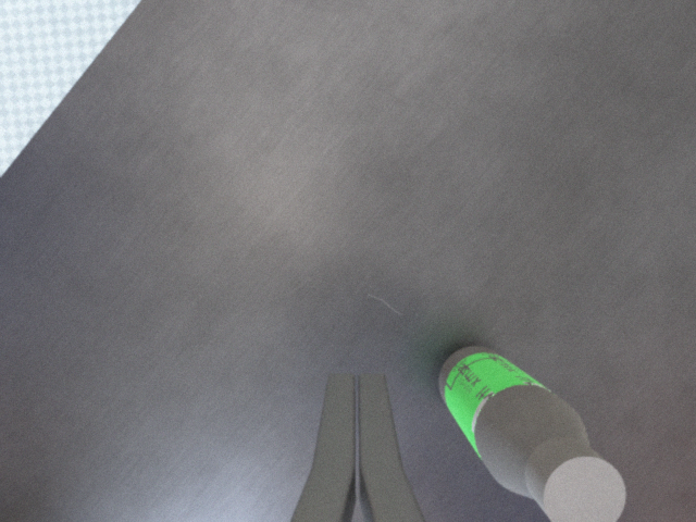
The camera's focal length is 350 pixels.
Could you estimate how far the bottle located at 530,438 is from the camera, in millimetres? 142
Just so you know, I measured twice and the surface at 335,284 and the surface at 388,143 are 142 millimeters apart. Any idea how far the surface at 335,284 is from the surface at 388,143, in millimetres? 142
